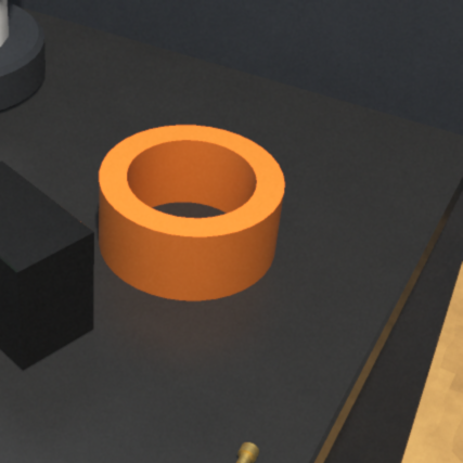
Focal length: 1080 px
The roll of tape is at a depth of 0.592 meters.
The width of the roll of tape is 0.104 meters.
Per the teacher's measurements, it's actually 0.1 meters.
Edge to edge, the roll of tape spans 0.1 meters.
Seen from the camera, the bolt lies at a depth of 0.504 meters.
